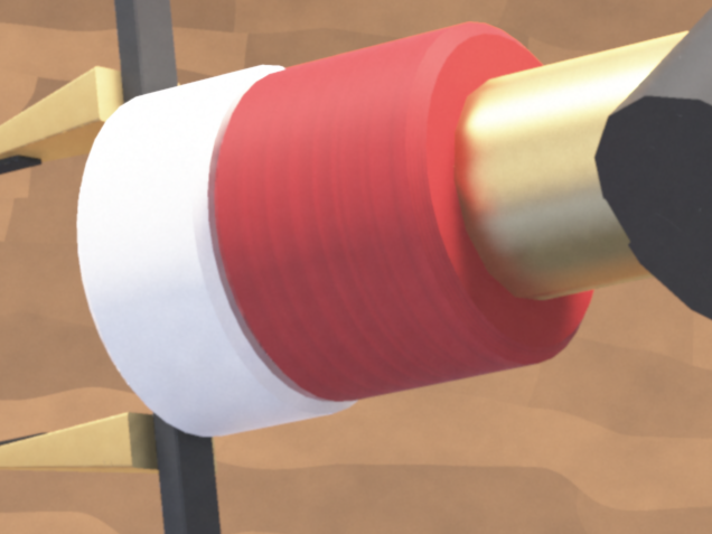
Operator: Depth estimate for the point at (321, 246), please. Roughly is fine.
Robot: 36 inches.
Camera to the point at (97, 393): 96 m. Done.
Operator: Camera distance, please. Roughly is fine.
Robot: That 96 m doesn't fit this picture. I'd estimate 96 inches.
